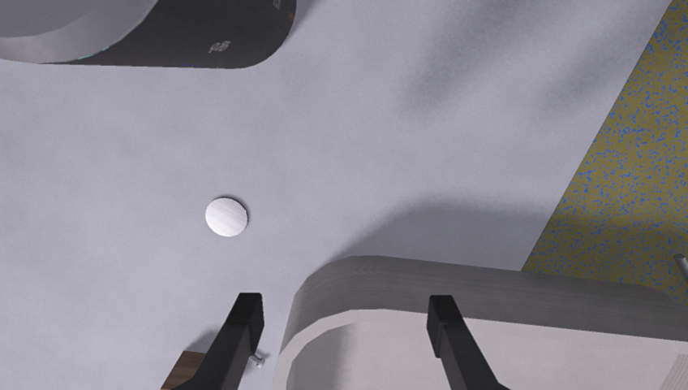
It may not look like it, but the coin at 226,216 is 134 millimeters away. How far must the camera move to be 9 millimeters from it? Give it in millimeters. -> 125 millimeters
